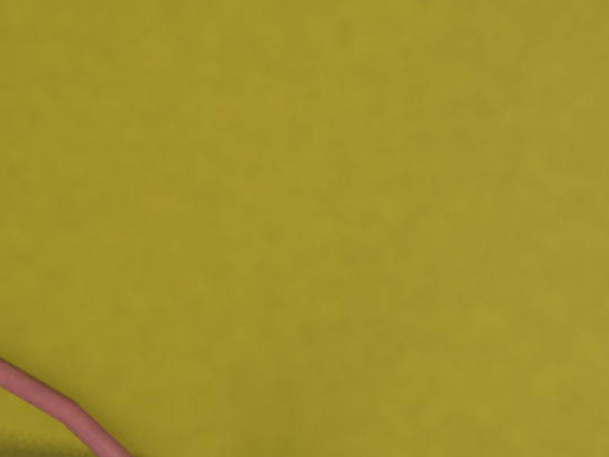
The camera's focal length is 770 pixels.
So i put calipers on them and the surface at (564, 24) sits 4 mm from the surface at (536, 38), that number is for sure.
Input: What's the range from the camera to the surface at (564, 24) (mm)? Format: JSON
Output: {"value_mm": 104}
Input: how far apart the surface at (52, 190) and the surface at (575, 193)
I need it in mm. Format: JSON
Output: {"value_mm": 73}
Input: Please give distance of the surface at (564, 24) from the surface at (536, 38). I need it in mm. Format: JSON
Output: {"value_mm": 4}
